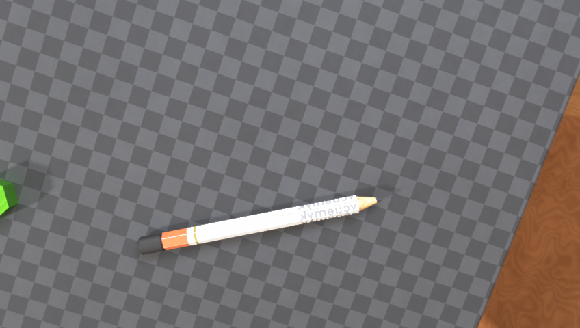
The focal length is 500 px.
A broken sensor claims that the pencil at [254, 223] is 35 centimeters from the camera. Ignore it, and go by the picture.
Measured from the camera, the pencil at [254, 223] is 26 centimeters away.
